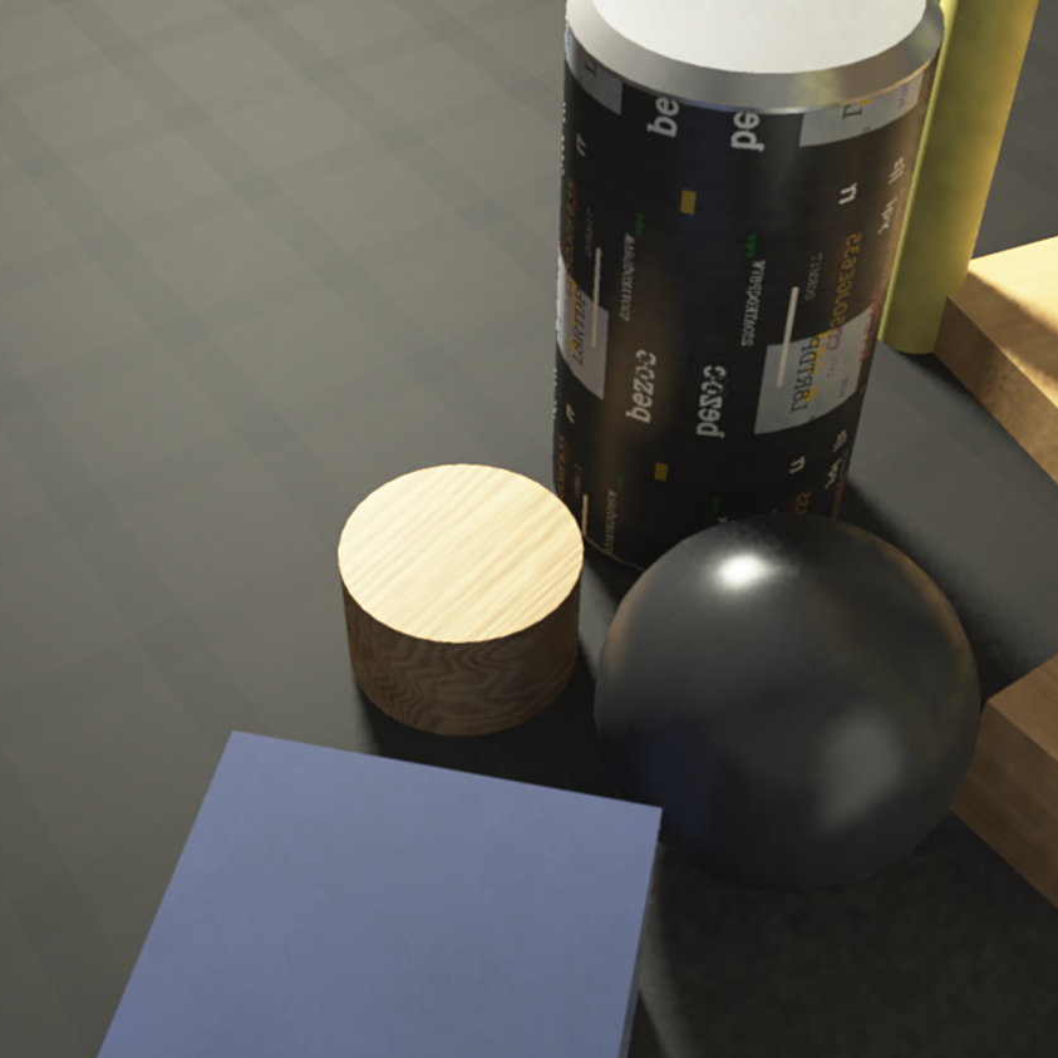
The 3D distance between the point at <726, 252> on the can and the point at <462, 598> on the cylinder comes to 8.1 centimetres.
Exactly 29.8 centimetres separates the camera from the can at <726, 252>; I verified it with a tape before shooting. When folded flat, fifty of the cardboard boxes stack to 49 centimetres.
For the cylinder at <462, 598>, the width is 4.9 centimetres.
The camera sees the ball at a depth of 26.5 centimetres.
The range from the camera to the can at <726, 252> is 29.8 centimetres.
